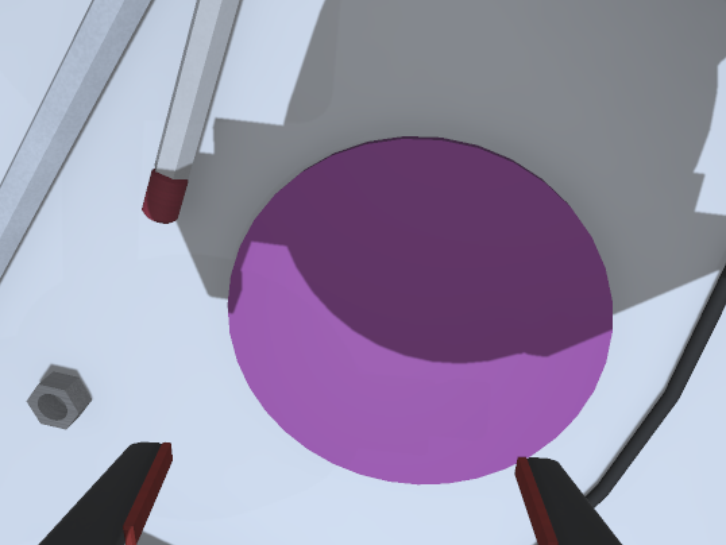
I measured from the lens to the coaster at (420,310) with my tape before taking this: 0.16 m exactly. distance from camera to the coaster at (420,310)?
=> 0.16 m
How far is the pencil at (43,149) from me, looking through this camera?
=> 0.15 m
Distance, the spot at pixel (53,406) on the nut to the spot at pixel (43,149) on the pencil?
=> 0.089 m
